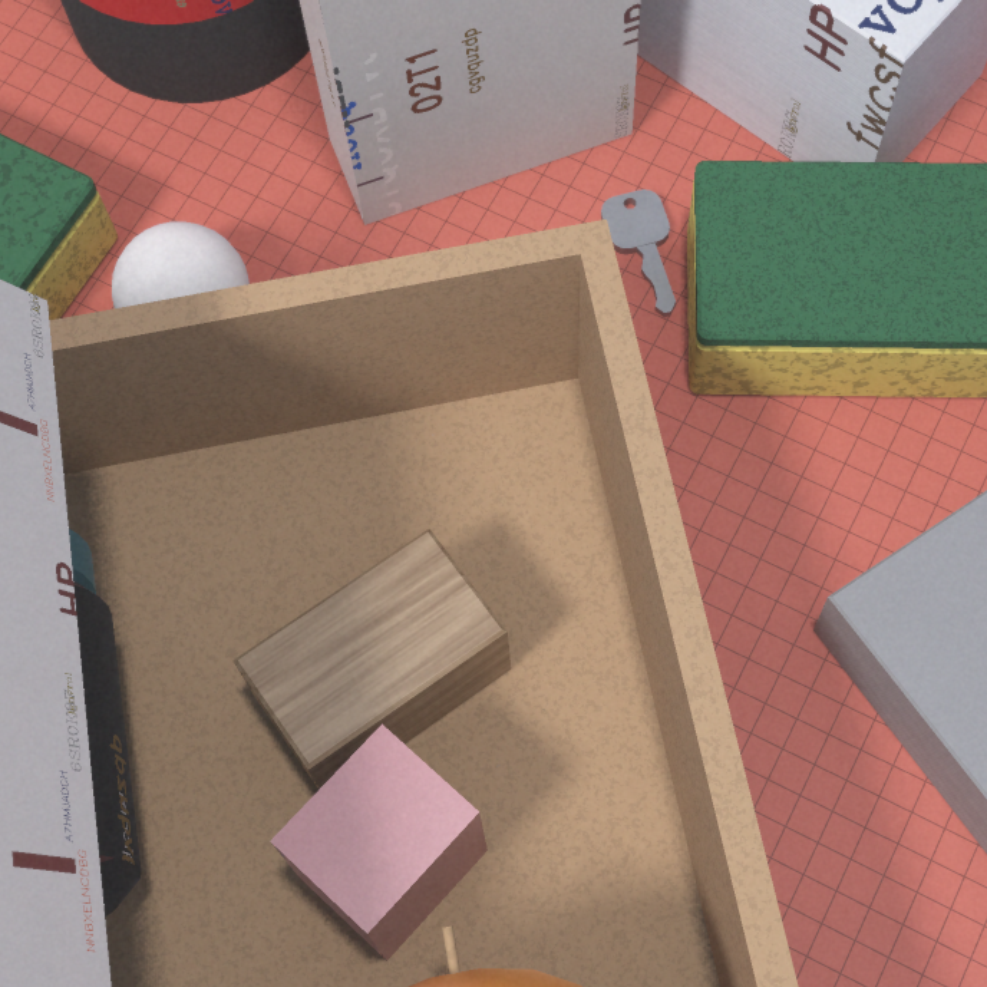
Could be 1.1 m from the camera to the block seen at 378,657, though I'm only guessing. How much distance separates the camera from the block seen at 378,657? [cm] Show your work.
Actual size ≈ 6.2 cm
Edges: (277, 730), (478, 594)
Size in the image = √((478 - 277)² + (730 - 594)²) = 243 px
Focal length ≈ 1720 px
Depth = focal length · actual size / size in the image = 1720 · 6.2 / 243 = 43.9 cm
